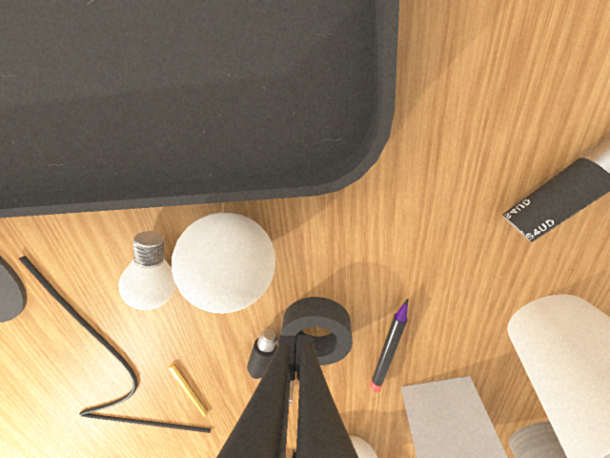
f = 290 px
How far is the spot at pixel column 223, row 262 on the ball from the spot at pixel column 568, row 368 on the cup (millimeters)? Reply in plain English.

That's roughly 195 mm.

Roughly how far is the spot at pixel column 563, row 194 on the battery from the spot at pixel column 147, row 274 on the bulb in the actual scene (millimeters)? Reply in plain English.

About 234 mm, straight-line.

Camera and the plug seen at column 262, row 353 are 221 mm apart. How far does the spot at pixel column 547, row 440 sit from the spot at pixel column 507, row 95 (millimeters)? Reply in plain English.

302 mm

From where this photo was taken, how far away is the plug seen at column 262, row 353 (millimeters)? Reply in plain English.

That's 221 mm.

